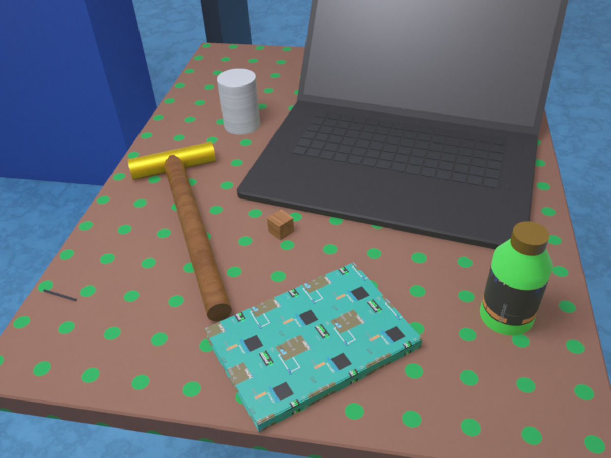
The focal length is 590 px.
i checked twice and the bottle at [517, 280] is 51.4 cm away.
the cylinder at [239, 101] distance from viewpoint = 80.2 cm
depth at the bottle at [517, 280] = 51.4 cm
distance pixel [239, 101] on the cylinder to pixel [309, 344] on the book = 39.2 cm
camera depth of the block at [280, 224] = 66 cm
